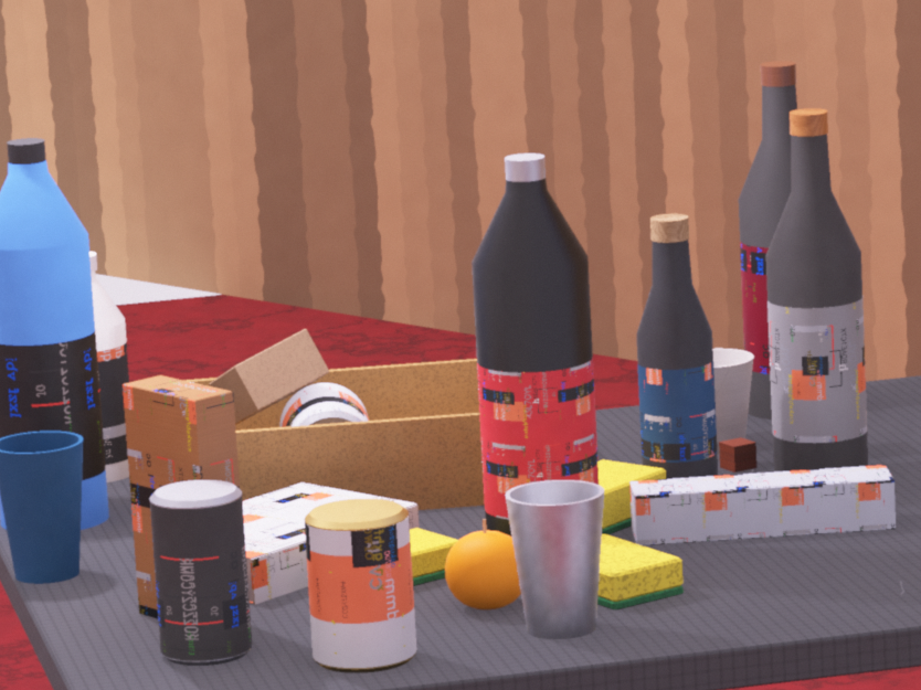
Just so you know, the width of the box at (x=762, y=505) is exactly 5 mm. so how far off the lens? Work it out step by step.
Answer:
5 mm can't be right, so I'll go by the picture.
Actual span: about 4.9 cm
Edges: (761, 474), (765, 536)
Span in pixels = sqrt((765 - 761)^2 + (536 - 474)^2) = 62 px
Focal length: about 4420 px
Depth = focal length * actual span / span in pixels = 4420 * 4.9 / 62 = 349.3 cm
